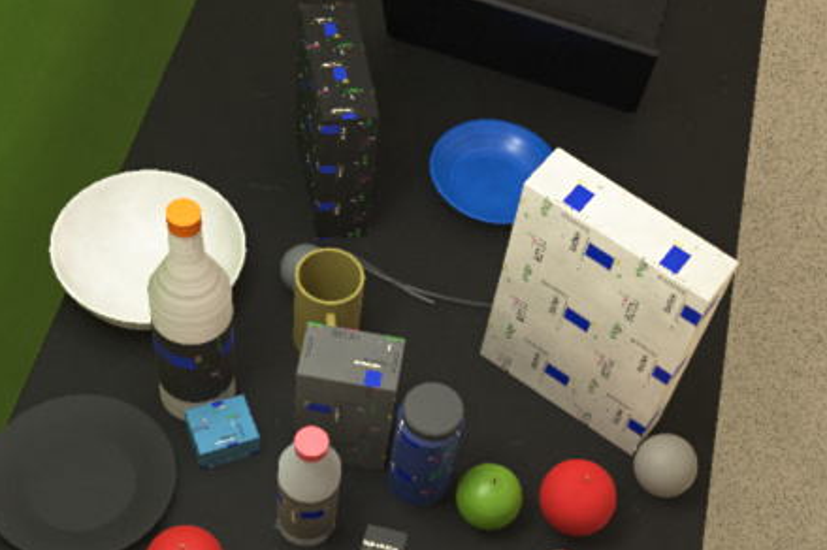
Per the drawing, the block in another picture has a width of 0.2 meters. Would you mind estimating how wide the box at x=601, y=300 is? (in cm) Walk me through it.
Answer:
Depth ~ 130.1 cm
Edges: (508, 246), (688, 361)
Apparent size = sqrt((688 - 508)**2 + (361 - 246)**2) = 214 px
Focal length ~ 1340 px
Physical size = depth * apparent size / focal length = 130.1 * 214 / 1340 = 20.8 cm
